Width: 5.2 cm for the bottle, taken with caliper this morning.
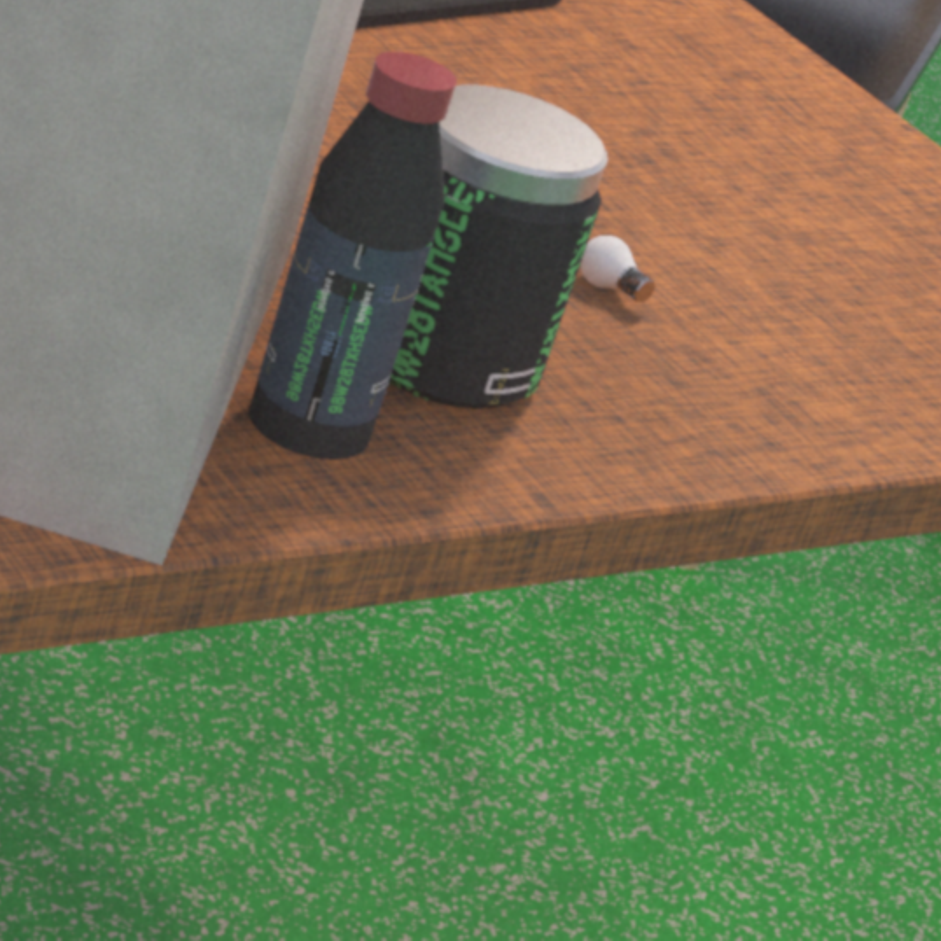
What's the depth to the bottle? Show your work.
Actual size = 5.2 cm (given)
Edge pixels: (299, 237), (422, 273)
Apparent size = √((422 - 299)² + (273 - 237)²) = 128 px
Focal length ≈ 2880 px
Distance = focal length · actual size / apparent size = 2880 · 5.2 / 128 = 117.0 cm
